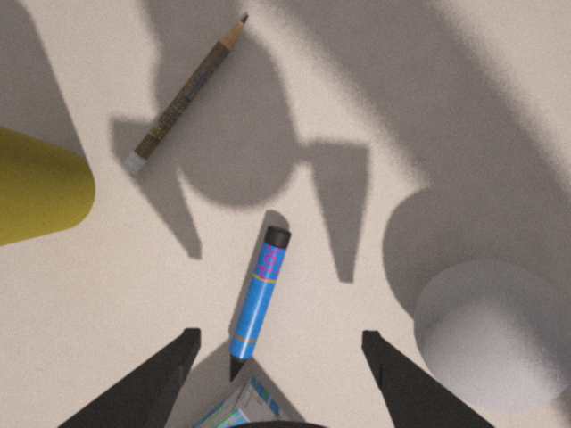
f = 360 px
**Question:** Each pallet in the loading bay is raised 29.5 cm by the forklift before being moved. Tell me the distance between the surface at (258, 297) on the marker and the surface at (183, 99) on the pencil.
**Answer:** About 12.4 cm

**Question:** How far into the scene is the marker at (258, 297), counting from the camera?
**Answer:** About 20.3 cm

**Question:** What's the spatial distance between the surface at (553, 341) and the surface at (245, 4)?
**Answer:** About 22.8 cm

